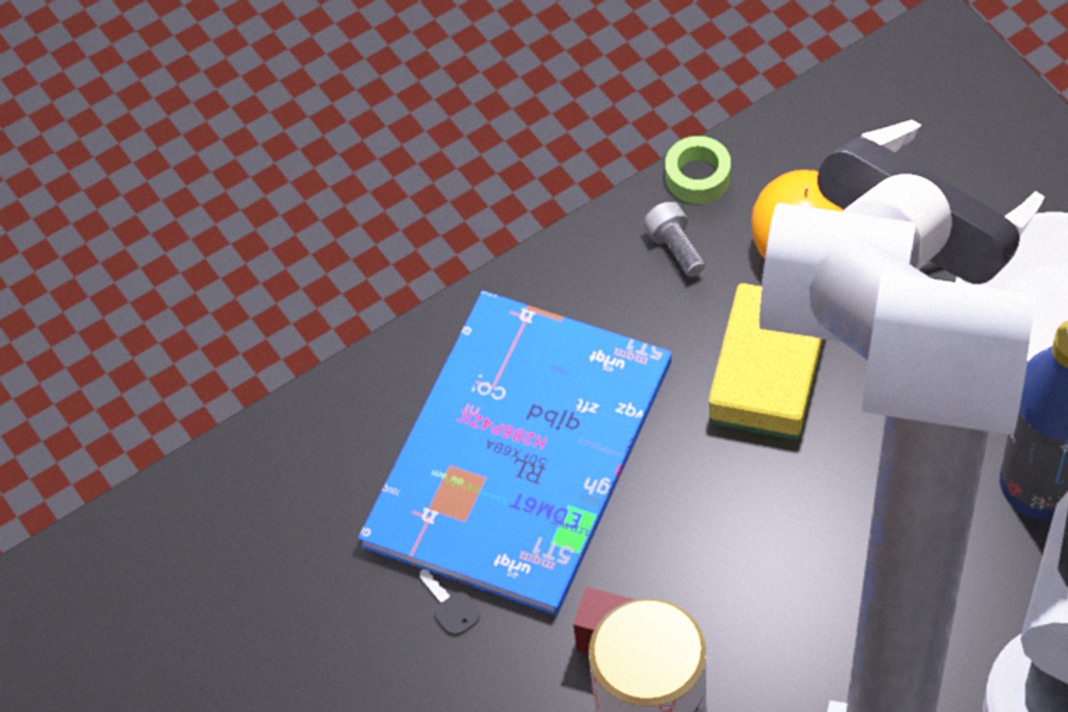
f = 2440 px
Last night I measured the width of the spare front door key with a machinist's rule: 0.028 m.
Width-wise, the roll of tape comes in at 0.05 m.
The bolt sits 1.8 m from the camera.
